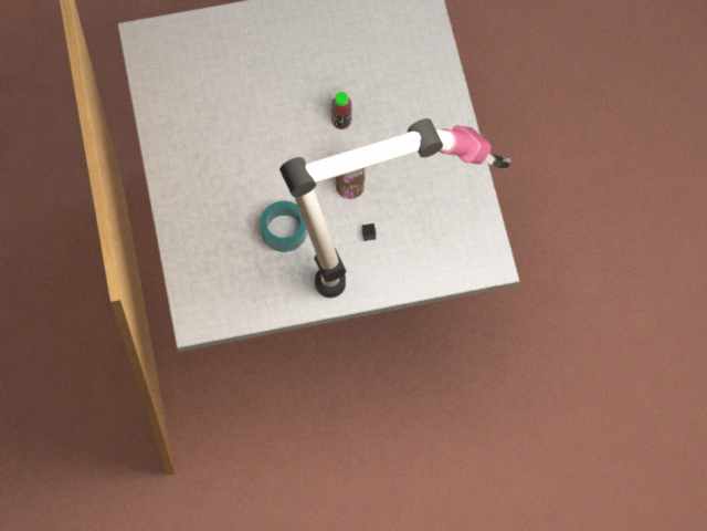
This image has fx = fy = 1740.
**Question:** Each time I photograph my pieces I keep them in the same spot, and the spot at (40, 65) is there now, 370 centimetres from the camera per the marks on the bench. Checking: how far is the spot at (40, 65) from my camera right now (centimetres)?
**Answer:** 370 centimetres

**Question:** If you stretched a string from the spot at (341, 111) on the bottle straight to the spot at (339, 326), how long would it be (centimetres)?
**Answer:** 72 centimetres

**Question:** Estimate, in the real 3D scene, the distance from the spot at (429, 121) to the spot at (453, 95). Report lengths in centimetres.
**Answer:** 51 centimetres

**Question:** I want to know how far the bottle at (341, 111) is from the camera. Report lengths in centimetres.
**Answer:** 287 centimetres

